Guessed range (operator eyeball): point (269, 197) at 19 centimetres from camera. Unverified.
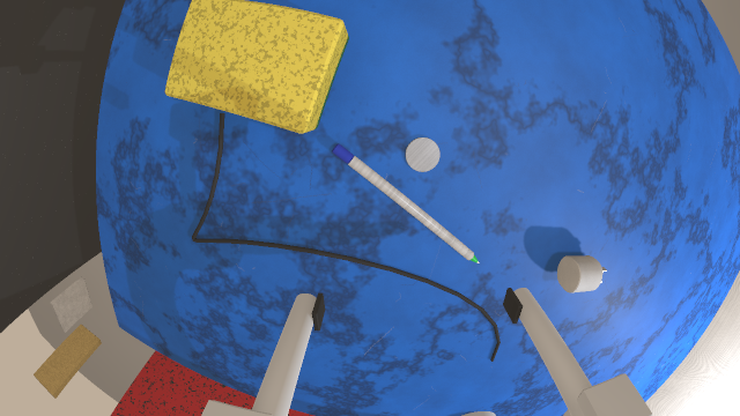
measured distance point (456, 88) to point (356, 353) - 26 centimetres.
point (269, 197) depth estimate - 21 centimetres.
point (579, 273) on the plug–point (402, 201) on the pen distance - 17 centimetres.
